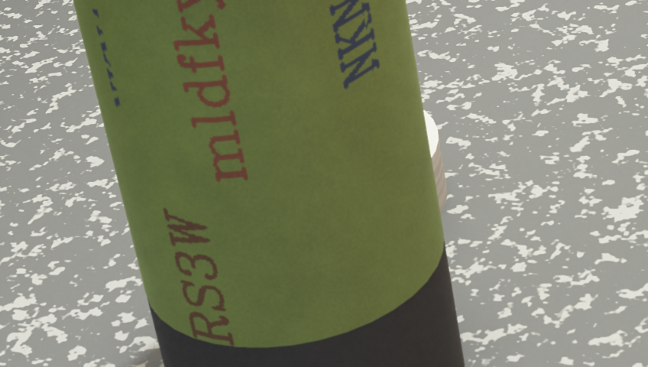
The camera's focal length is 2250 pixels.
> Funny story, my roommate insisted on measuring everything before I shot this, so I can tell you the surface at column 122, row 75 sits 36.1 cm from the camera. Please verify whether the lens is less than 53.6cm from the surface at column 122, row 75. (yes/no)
yes
